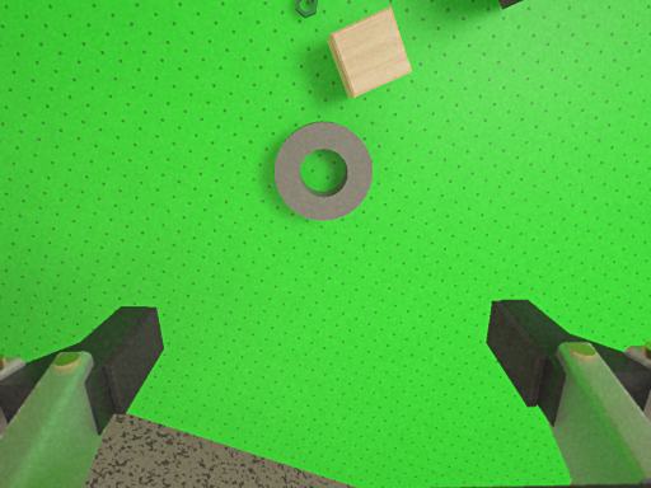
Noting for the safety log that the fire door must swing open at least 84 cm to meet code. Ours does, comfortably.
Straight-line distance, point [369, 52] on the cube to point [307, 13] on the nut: 5.2 cm.
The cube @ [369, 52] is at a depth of 23.4 cm.
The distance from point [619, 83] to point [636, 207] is 9.3 cm.
